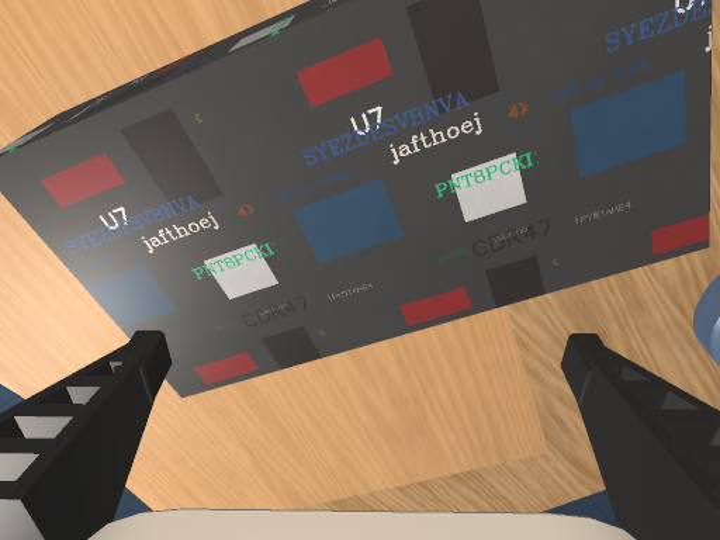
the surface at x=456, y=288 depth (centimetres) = 20.2
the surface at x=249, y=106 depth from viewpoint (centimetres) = 16
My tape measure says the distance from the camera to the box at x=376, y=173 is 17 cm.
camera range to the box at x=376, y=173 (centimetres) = 17
